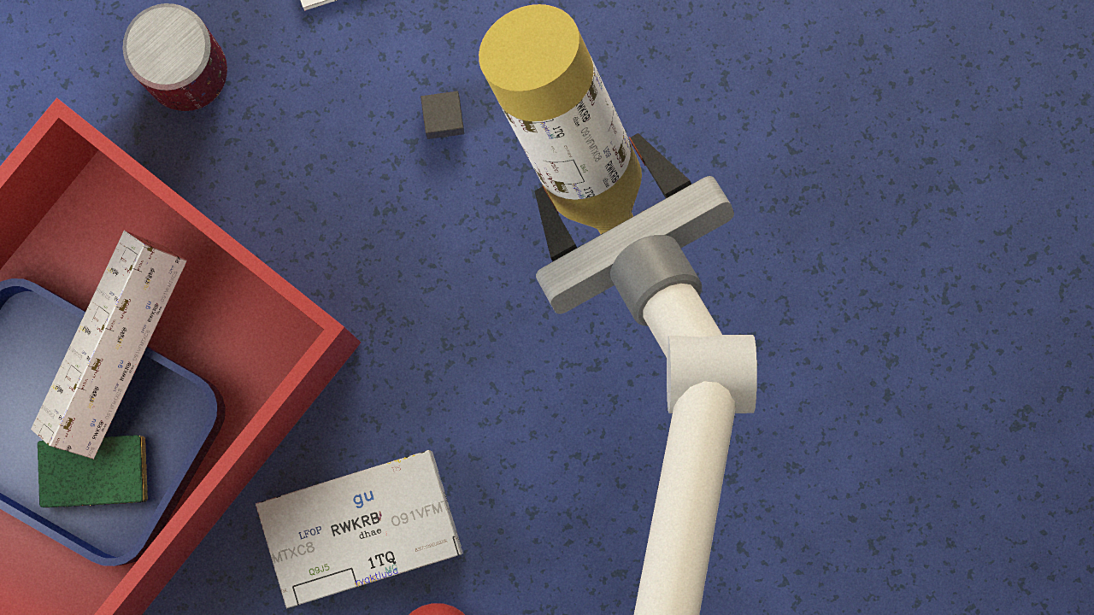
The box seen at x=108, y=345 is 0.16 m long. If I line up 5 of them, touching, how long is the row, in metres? 0.8
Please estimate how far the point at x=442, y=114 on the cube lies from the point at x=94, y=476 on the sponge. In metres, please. 0.36
